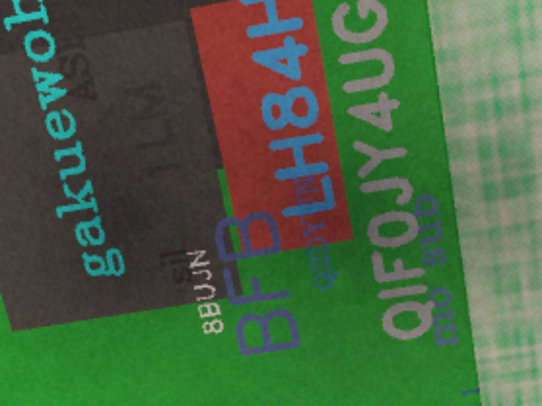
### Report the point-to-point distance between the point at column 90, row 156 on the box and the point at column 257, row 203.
It's about 4.1 cm.

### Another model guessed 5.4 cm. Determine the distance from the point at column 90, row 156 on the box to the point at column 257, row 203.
Estimated: 4.1 cm.

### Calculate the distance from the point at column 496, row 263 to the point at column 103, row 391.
That's roughly 11.1 cm.

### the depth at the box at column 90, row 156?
20.6 cm or so.

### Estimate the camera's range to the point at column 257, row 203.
Maybe 20.4 cm.

